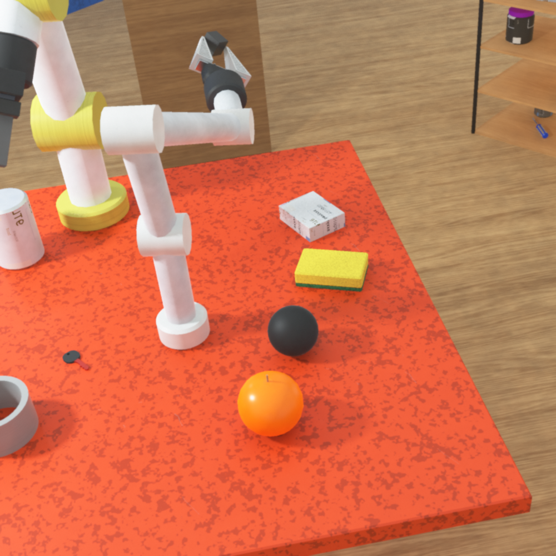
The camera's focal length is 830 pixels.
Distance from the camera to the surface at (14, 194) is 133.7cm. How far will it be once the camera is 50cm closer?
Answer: Going by the figure you gave, it's 83.7cm.
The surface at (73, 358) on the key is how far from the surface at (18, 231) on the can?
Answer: It comes to 27.3cm.
